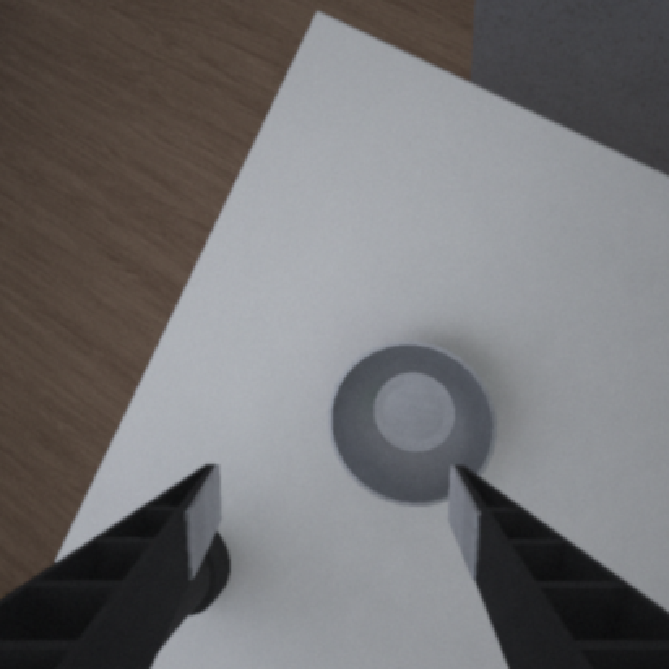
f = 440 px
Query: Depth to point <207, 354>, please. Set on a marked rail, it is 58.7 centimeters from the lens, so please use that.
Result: 58.7 centimeters
